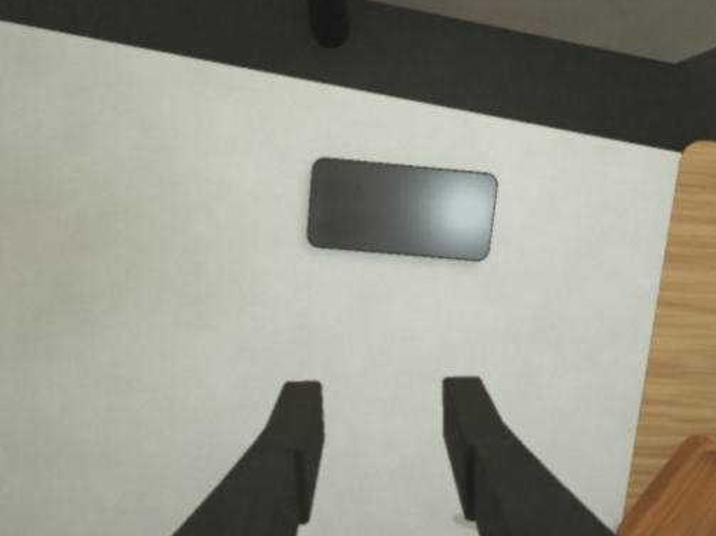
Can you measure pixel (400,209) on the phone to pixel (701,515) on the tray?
37.5 centimeters
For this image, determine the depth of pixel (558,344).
41.4 centimeters
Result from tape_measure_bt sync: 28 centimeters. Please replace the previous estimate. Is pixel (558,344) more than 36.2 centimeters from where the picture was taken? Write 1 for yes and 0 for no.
0
